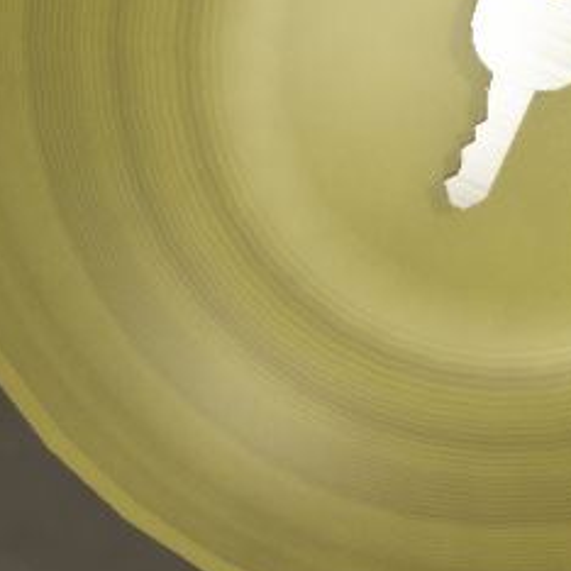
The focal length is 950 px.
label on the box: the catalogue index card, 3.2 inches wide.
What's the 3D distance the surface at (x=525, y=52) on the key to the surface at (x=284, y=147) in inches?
About 1.6 inches.
